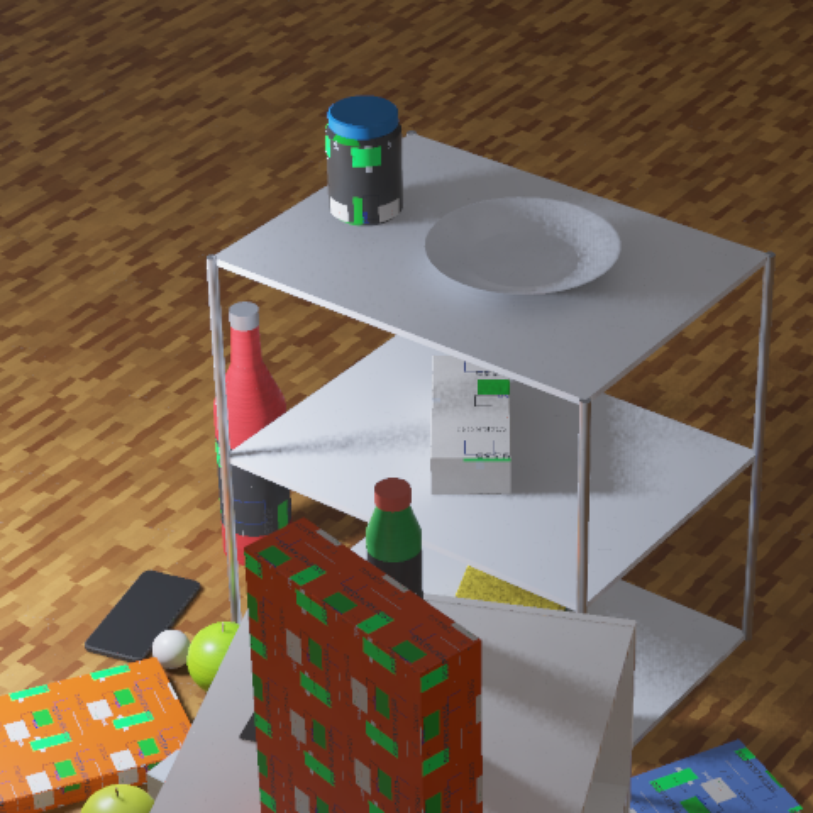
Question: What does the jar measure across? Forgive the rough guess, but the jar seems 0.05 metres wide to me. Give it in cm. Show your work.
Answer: Depth ~ 262.8 cm
Edge pixels: (328, 162), (403, 159)
Span in pixels = sqrt((403 - 328)**2 + (162 - 159)**2) = 75 px
Focal length ~ 2750 px
Physical span = depth * span in pixels / focal length = 262.8 * 75 / 2750 = 7.2 cm
